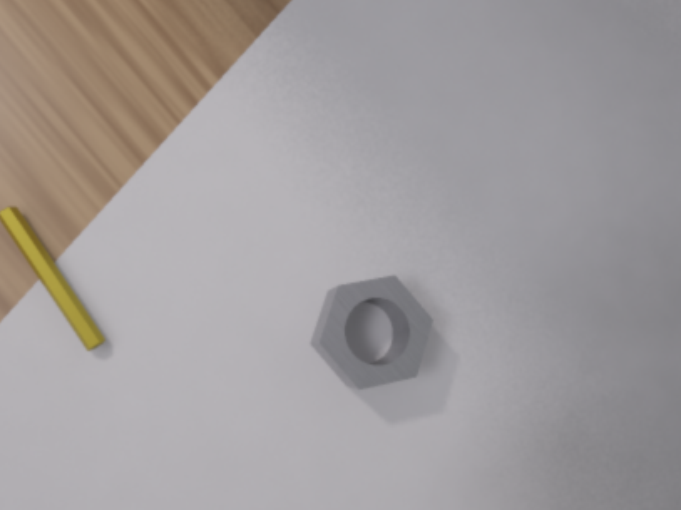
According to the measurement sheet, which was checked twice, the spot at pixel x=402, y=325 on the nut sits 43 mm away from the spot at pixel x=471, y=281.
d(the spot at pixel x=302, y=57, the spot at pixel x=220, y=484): 177 mm
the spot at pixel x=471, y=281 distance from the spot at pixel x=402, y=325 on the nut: 43 mm
